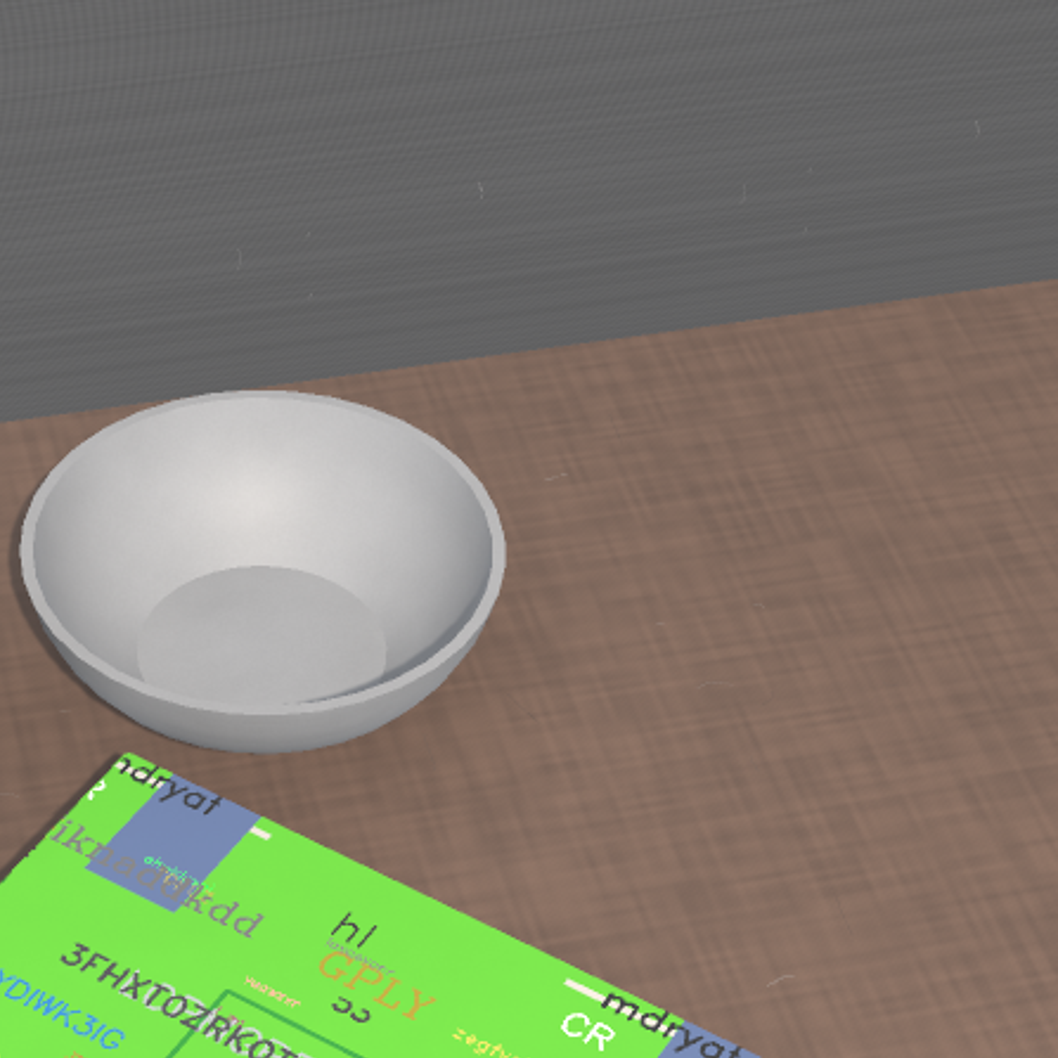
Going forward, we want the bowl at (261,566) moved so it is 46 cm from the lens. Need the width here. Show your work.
Depth ≈ 81.1 cm
Endpoints: (22, 571), (502, 571)
Size in pixels = 502 − 22 = 480 px
Focal length ≈ 3450 px
Real size = depth × size in pixels / focal length = 81.1 × 480 / 3450 = 11.3 cm
